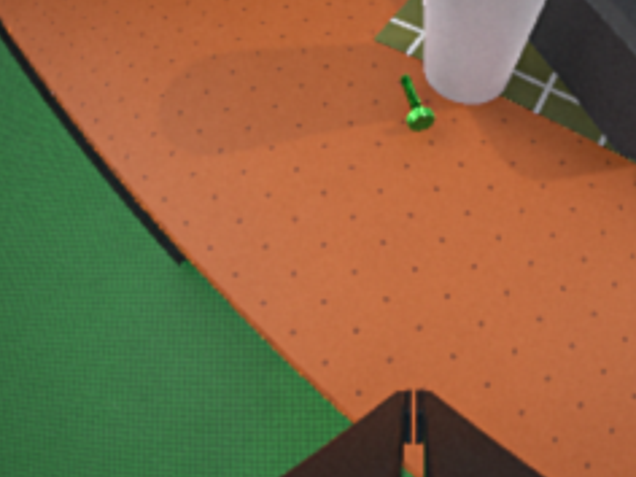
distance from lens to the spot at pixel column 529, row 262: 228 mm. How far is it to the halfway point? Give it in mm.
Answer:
114
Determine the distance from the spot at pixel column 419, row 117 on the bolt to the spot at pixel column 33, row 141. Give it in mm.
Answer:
1484
